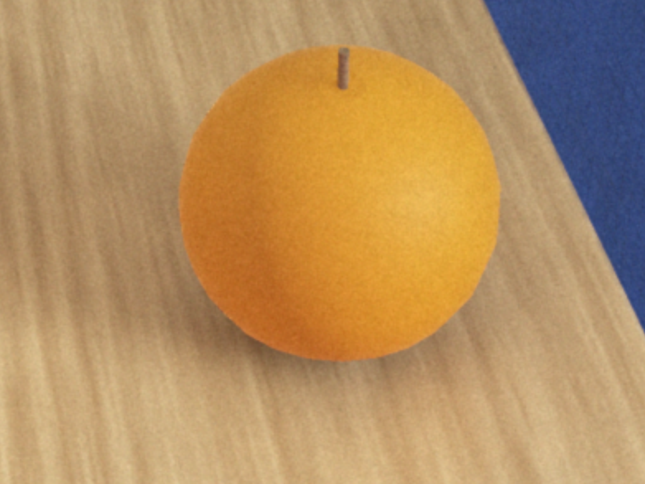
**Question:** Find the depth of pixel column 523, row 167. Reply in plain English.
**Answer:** Pixel column 523, row 167 sits about 57.4 centimeters away.

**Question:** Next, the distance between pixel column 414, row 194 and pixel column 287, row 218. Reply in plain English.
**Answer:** Straight line: 2.9 centimeters.

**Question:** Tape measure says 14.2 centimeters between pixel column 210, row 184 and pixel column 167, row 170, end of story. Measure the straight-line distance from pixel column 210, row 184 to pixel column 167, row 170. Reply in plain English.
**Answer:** 14.2 centimeters

